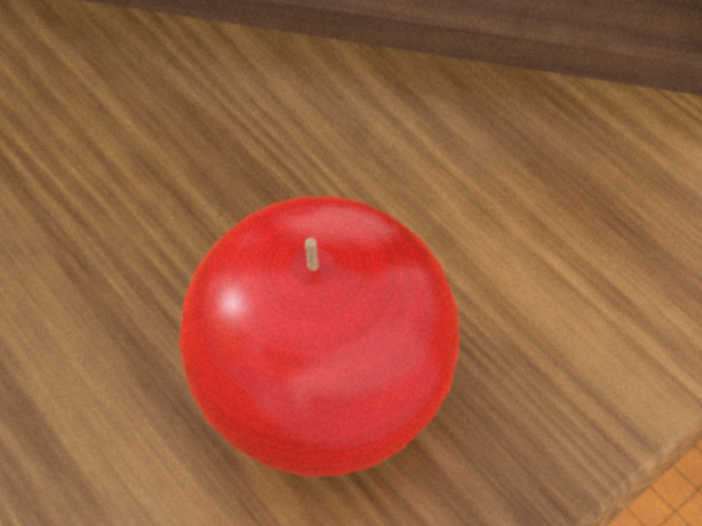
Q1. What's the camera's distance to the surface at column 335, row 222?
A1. 263mm.

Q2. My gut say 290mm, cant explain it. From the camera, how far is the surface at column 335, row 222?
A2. 263mm.

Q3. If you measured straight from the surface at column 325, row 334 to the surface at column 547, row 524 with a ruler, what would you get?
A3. 89mm.

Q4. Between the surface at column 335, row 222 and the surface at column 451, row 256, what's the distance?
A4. 80mm.

